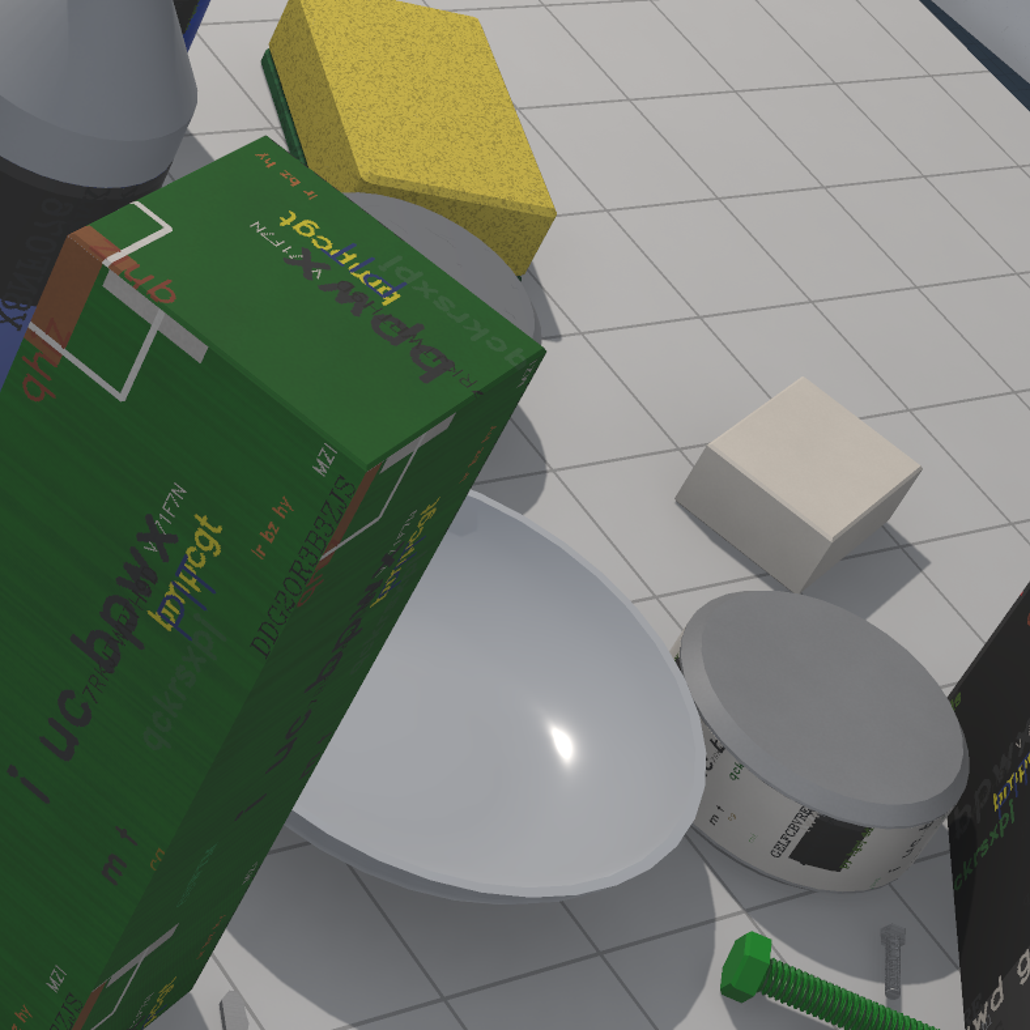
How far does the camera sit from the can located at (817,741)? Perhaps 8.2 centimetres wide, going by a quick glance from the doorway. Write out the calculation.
Actual span: about 8.2 cm
Endpoints: (671, 654), (935, 830)
Apparent span = sqrt((935 - 671)^2 + (830 - 654)^2) = 317 px
Focal length: about 3430 px
Distance = focal length * actual span / apparent span = 3430 * 8.2 / 317 = 88.7 cm
